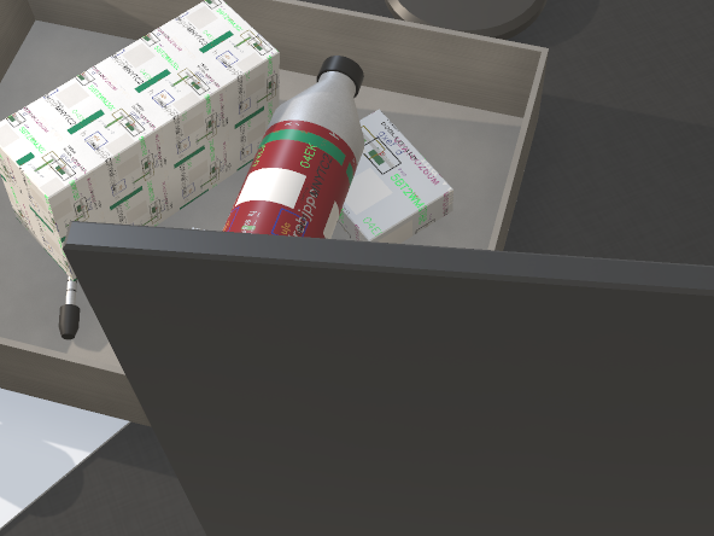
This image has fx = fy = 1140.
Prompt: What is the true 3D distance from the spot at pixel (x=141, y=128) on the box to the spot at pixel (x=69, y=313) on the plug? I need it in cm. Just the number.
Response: 13.4

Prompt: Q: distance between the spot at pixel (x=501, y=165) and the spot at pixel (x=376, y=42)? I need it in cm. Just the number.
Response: 12.3

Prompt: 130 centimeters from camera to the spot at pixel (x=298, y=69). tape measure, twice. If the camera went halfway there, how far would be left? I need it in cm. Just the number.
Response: 65

